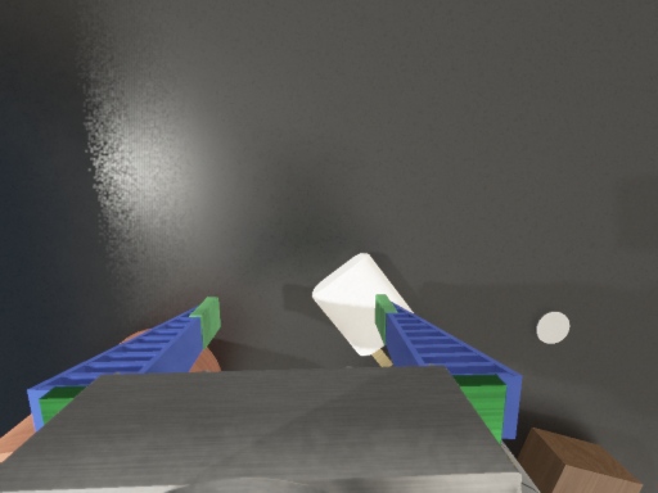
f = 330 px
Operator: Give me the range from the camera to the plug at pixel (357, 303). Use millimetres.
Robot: 179
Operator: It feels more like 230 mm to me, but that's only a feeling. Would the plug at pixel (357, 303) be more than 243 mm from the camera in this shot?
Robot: no
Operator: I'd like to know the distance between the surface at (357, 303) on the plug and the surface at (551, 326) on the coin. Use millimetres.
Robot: 128
